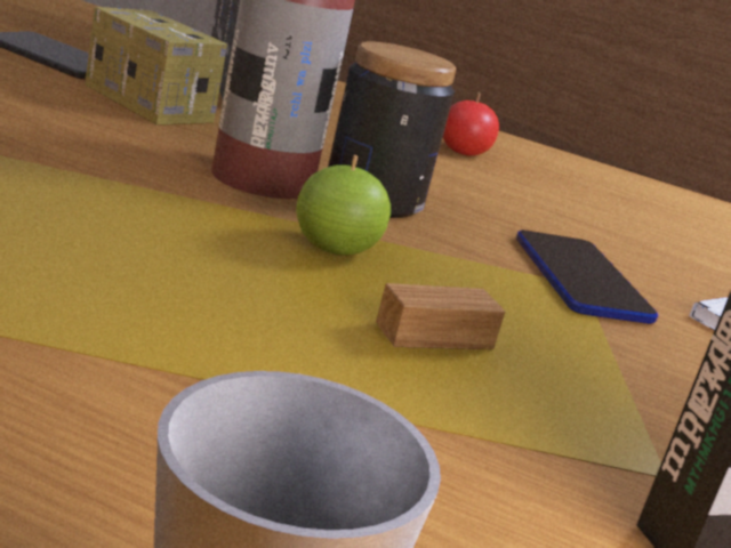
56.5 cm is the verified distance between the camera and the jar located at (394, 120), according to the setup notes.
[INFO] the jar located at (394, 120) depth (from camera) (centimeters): 56.5
